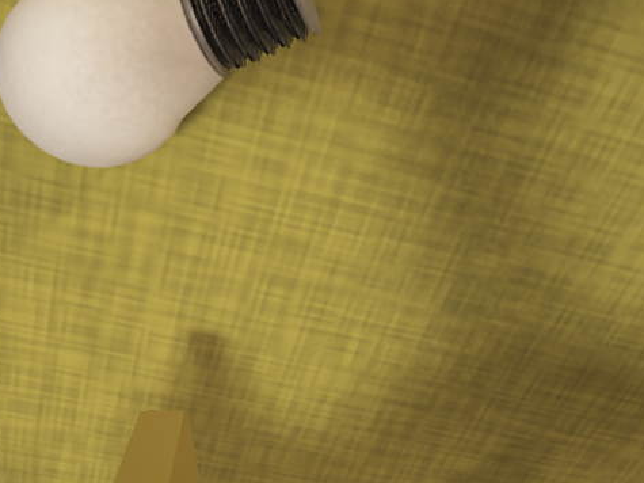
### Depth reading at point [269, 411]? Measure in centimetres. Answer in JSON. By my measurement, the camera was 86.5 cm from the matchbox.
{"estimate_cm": 12.8}

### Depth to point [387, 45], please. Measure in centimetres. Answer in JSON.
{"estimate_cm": 9.2}

